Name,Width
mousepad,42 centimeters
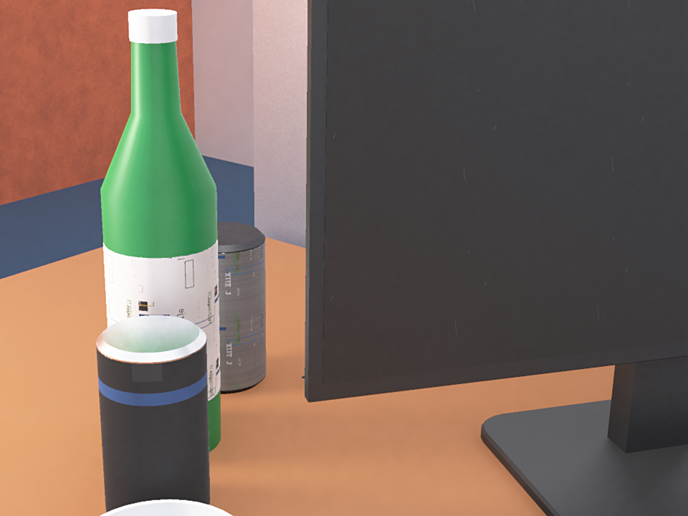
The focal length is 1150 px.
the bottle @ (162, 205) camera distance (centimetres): 72.9
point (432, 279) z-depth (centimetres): 69.4
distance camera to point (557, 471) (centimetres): 77.1
